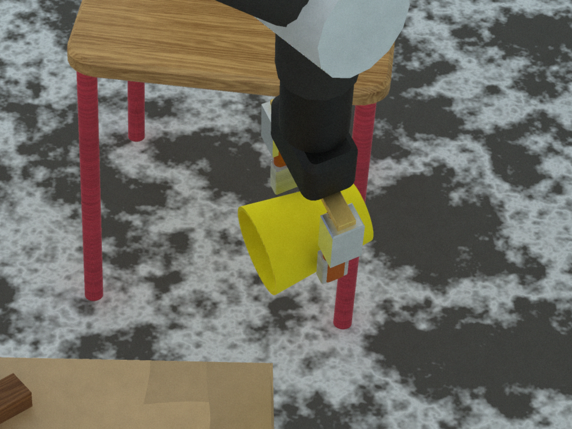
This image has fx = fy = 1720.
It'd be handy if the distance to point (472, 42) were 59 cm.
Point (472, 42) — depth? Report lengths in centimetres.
314.1 cm
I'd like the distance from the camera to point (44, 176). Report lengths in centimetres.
280.8 cm
